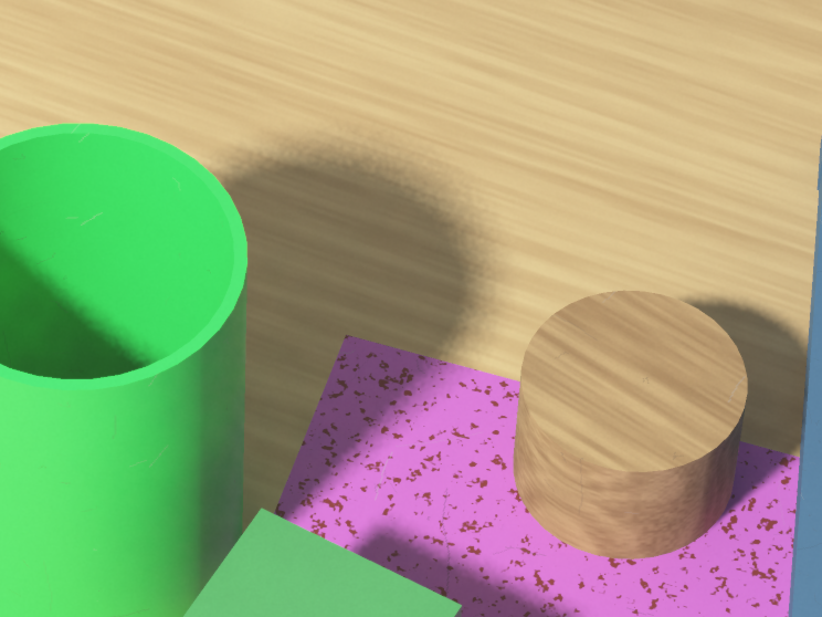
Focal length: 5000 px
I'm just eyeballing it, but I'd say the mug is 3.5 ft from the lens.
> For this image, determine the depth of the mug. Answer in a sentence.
The camera is 4 ft from the mug.
